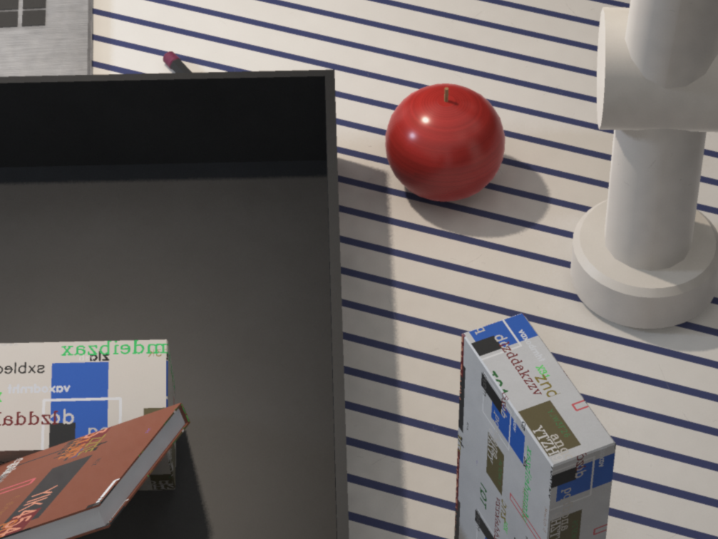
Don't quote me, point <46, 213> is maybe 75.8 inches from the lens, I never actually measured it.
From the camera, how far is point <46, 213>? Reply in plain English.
The distance between the lens and point <46, 213> is 59.9 inches.
